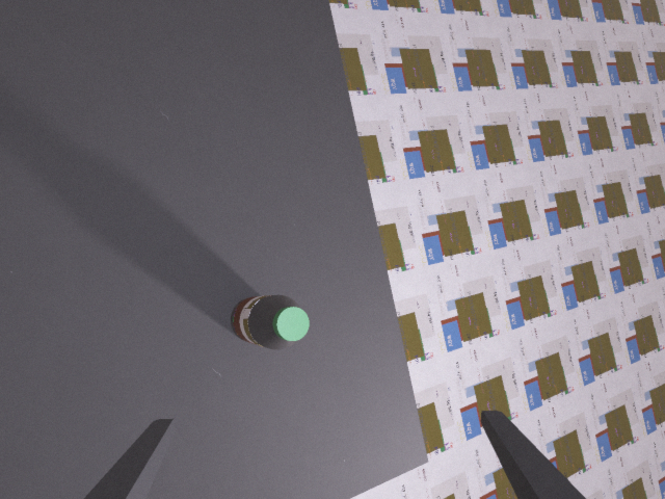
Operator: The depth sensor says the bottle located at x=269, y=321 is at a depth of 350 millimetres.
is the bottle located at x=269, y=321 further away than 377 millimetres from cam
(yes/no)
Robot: No
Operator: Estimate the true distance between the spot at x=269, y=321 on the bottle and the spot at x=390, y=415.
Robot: 230 millimetres
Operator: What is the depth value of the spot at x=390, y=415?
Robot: 502 millimetres
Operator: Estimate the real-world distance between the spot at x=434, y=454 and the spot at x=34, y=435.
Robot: 1185 millimetres
